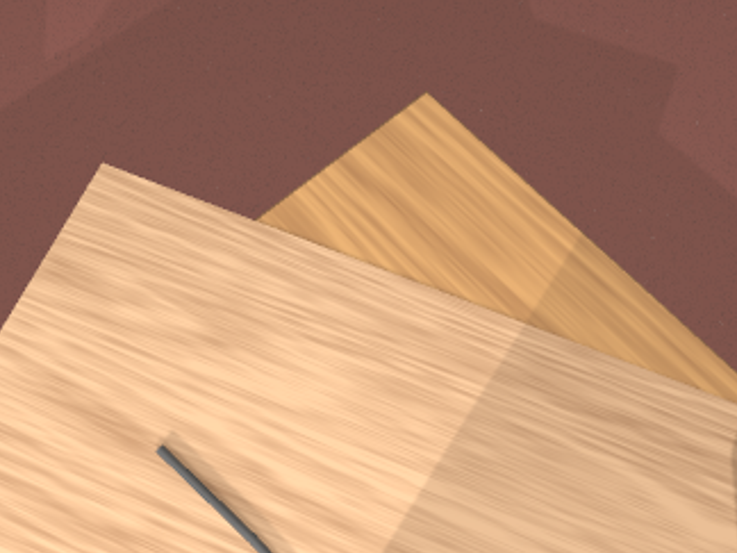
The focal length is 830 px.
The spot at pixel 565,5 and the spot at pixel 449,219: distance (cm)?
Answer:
About 106.5 centimetres, straight-line.
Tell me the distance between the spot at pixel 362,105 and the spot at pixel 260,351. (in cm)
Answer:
Approximately 93.2 centimetres.
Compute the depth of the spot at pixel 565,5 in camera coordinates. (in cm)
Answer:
About 136.1 centimetres.
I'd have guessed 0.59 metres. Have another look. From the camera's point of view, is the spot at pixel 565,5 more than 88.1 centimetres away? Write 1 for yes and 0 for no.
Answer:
1
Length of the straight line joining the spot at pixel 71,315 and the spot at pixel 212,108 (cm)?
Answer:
The distance is about 91.4 centimetres.
